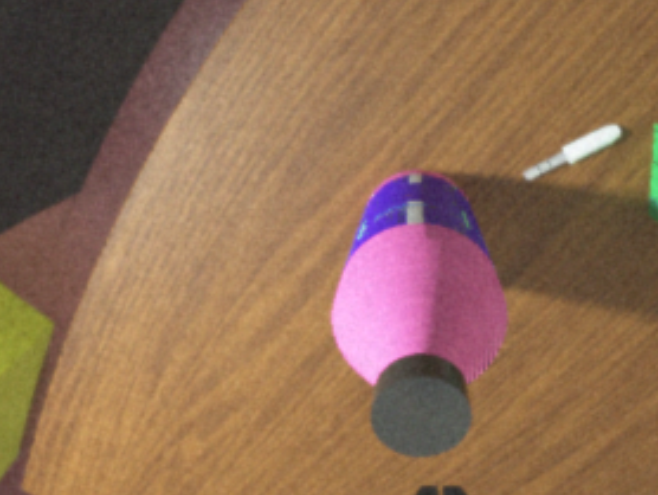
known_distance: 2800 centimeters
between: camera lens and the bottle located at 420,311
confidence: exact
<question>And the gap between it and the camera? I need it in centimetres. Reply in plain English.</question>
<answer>2800 centimeters can't be right. It looks like about 16.7 centimeters.</answer>
